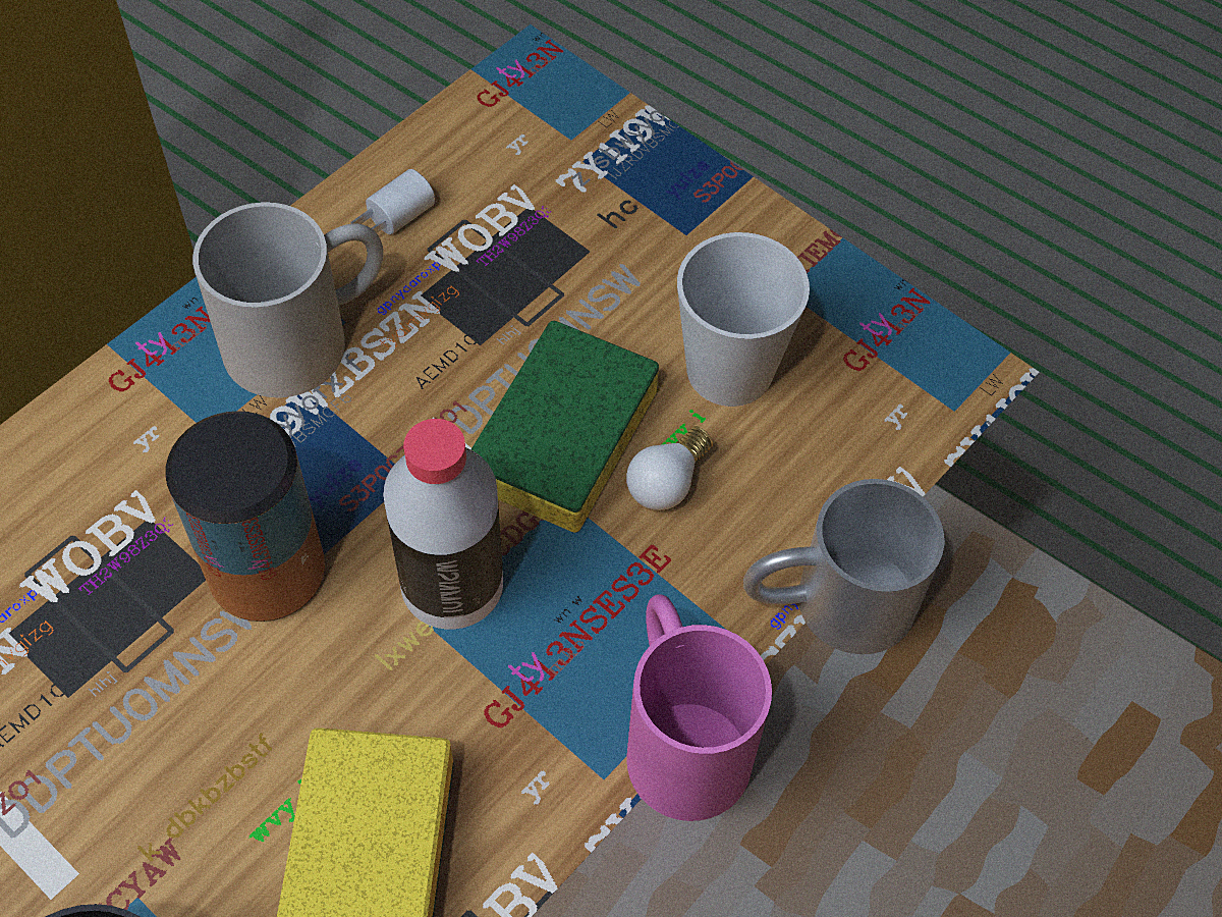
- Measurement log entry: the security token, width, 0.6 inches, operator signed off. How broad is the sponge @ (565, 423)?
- 3.1 inches
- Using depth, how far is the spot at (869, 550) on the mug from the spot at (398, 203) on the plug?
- 14.6 inches
